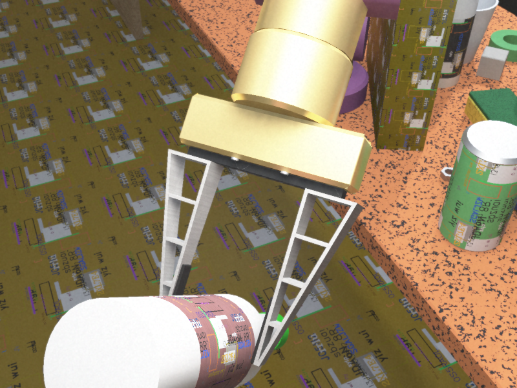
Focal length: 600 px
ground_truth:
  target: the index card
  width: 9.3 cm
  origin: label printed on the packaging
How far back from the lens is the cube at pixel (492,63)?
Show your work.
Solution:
Actual size: about 3.3 cm
Edge pixels: (480, 60), (504, 66)
Apparent size = sqrt((504 - 480)^2 + (66 - 60)^2) = 25 px
Depth = focal length * actual size / apparent size = 600 * 3.3 / 25 = 79.2 cm
